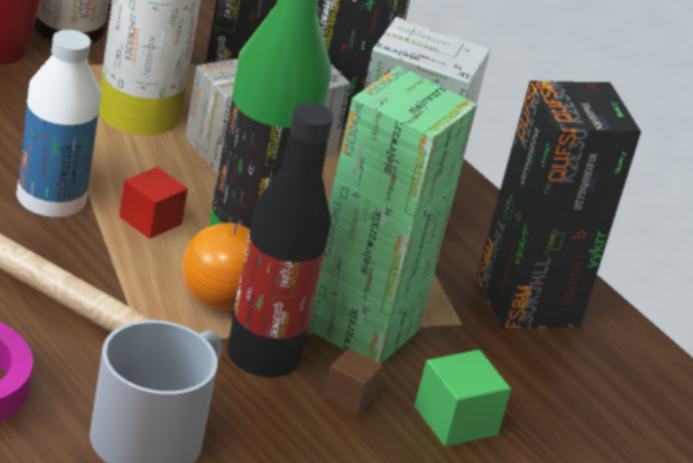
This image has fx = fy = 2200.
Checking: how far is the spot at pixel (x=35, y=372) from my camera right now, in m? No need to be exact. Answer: 1.7 m
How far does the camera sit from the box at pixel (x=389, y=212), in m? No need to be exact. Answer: 1.7 m
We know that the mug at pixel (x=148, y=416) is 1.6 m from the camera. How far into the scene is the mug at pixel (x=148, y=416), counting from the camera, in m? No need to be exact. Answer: 1.6 m
